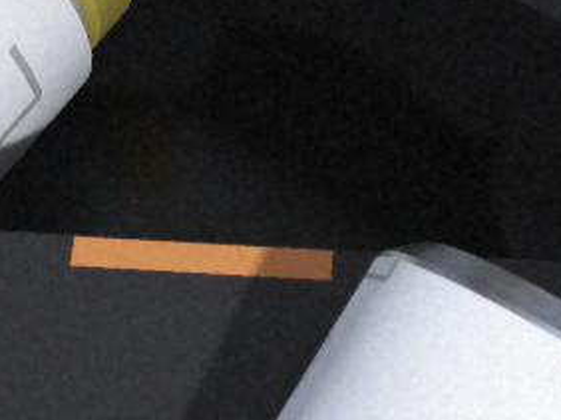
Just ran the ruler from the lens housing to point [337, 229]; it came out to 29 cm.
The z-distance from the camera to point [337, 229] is 29 cm.
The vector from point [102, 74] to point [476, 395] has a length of 16.4 cm.
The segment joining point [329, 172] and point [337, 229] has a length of 1.2 cm.
